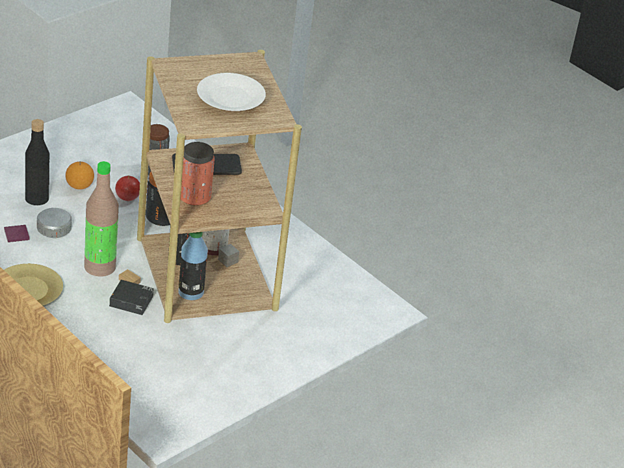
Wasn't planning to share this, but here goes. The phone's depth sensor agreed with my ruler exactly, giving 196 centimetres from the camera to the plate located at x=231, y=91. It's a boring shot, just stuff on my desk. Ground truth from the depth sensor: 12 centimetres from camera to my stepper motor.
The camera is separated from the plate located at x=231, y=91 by 196 centimetres.
